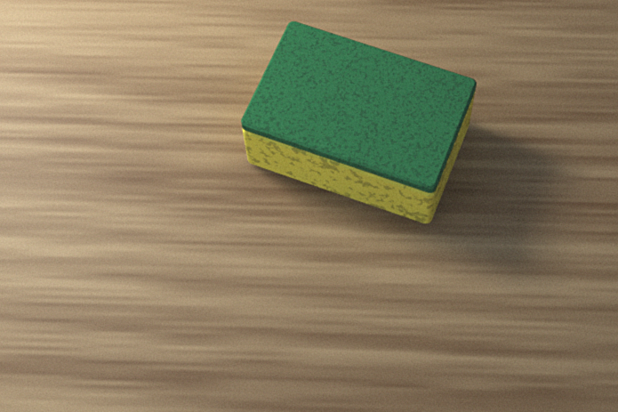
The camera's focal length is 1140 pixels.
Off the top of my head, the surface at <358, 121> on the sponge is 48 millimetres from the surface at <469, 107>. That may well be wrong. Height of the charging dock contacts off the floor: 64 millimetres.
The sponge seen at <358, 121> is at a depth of 482 millimetres.
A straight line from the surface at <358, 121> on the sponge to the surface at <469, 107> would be 51 millimetres long.
